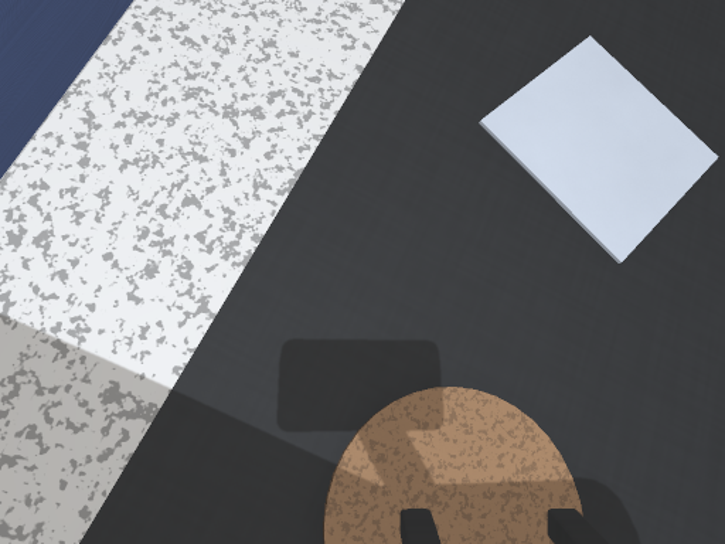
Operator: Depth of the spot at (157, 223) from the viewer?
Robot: Estimated at 0.207m.
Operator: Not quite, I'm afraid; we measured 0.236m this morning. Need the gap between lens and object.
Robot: The depth is 0.236m.
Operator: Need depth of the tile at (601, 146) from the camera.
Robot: The camera is 0.296m from the tile at (601, 146).
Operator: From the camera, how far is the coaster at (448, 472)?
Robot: That's 0.22m.
